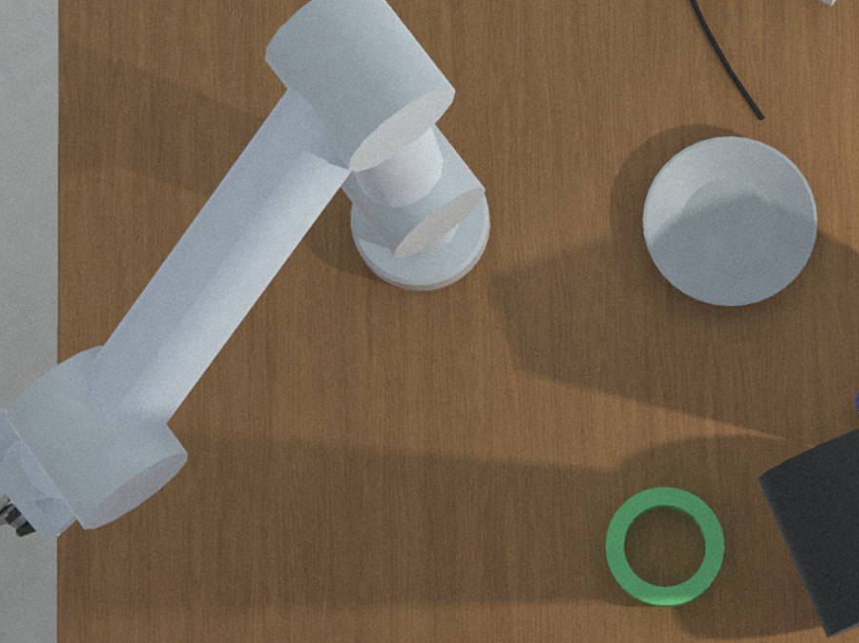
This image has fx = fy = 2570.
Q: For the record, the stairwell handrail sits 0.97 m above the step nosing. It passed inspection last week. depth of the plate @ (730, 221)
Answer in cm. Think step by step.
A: Actual size ≈ 16.3 cm
Endpoints: (652, 182), (807, 259)
Apparent size = √((807 − 652)² + (259 − 182)²) = 173 px
Distance = focal length × actual size / apparent size = 2570 × 16.3 / 173 = 242.1 cm
